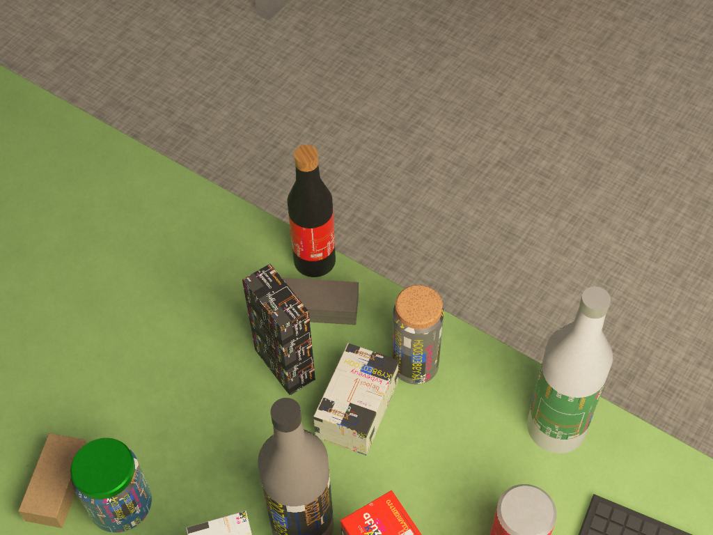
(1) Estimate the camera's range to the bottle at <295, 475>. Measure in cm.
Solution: 111.8 centimetres
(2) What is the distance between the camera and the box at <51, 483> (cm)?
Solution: 130.4 centimetres
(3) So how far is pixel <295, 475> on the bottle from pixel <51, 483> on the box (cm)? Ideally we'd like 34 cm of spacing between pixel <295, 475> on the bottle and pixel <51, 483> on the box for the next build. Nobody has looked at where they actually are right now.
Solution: 36.3 centimetres
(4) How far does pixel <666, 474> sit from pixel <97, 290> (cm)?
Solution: 80.4 centimetres
